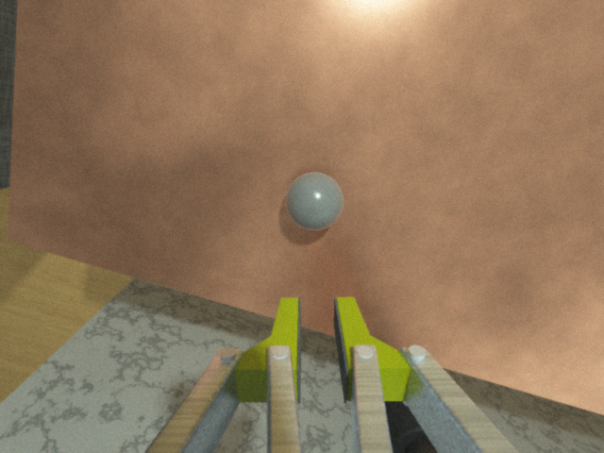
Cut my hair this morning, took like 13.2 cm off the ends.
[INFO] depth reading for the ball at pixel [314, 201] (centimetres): 34.1
